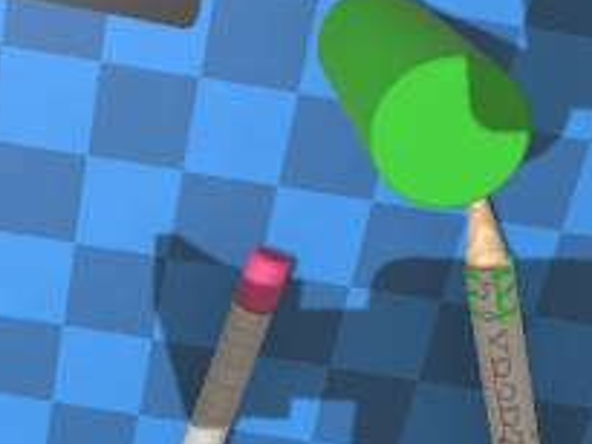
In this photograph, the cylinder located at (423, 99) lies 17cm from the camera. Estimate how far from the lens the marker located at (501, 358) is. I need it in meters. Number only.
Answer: 0.265
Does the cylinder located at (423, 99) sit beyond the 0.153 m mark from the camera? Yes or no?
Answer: Yes
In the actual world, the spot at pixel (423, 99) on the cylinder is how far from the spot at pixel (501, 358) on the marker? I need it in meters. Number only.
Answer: 0.114
